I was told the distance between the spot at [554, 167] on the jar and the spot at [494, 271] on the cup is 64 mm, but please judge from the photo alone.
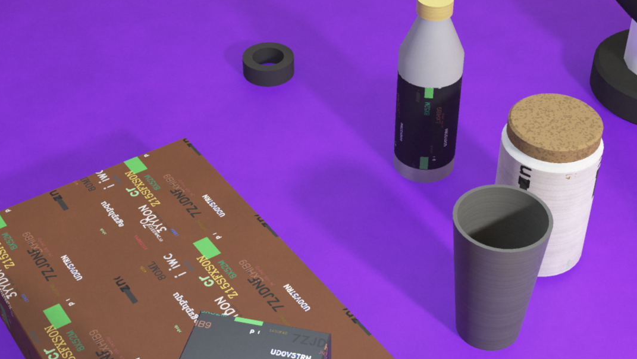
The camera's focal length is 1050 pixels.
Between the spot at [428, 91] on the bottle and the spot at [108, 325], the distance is 323 mm.
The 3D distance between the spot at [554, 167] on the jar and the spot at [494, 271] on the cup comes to 100 mm.
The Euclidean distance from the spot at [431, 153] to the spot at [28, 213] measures 340 mm.
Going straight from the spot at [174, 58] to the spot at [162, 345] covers 435 mm.
